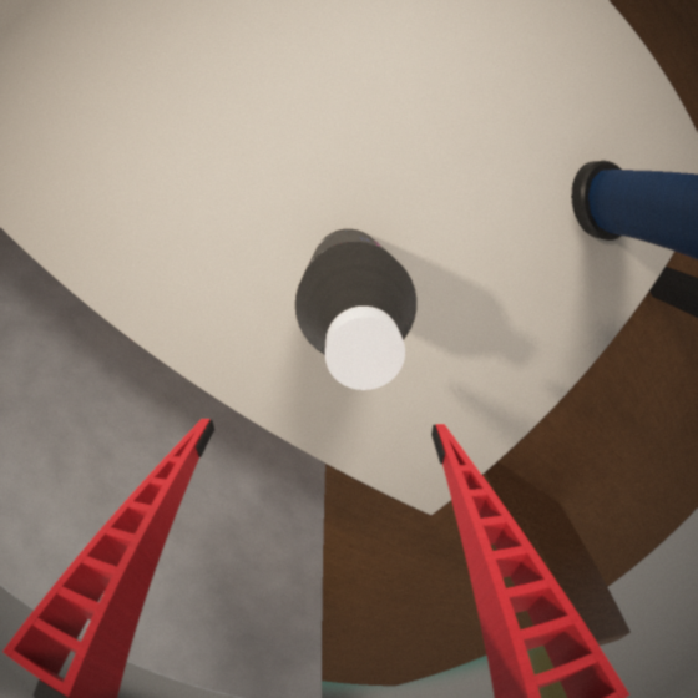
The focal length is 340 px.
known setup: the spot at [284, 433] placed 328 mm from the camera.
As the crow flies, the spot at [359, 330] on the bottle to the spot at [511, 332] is 240 mm.
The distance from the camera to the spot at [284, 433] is 328 mm.
